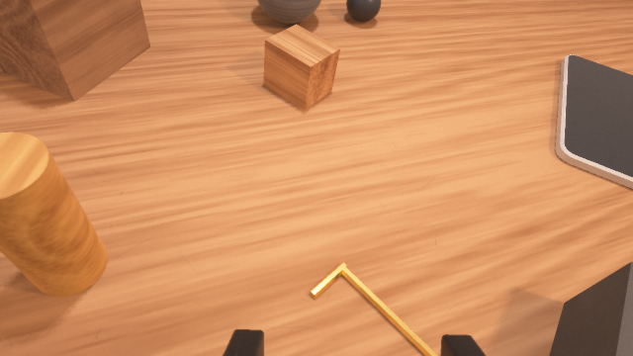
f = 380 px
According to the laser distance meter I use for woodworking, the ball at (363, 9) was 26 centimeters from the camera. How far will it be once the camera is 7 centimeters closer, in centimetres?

19 centimeters.

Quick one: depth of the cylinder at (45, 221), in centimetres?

~10.2 centimeters.

